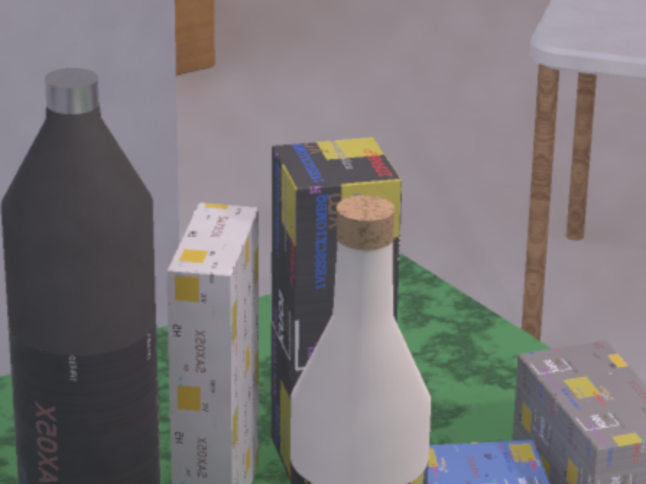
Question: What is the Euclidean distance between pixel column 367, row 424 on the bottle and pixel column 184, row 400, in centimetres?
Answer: 22.5 centimetres

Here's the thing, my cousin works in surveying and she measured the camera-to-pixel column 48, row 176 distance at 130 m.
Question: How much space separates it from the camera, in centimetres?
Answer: Roughly 126.3 centimetres. The 130 m figure must have the wrong number or unit.

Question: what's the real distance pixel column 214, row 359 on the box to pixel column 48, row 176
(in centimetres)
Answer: 15.9 centimetres

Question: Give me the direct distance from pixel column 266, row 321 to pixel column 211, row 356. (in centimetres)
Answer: 32.1 centimetres

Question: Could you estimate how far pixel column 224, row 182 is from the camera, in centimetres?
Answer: 354.6 centimetres

